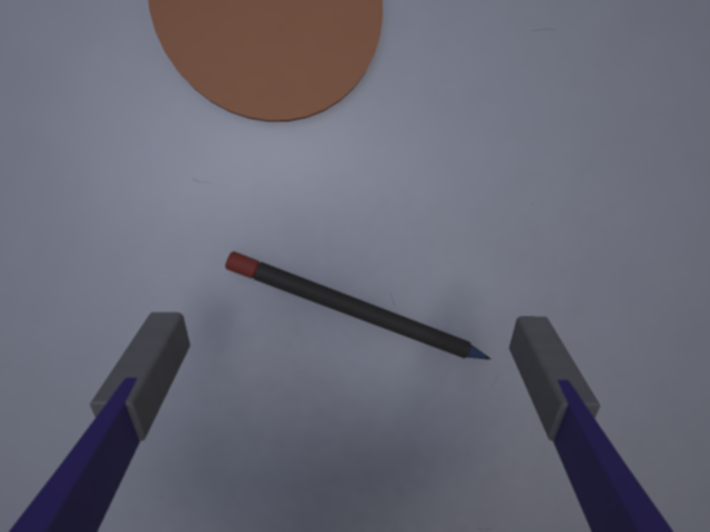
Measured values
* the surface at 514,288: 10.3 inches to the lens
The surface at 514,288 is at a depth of 10.3 inches.
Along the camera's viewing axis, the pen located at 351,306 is 9.5 inches out.
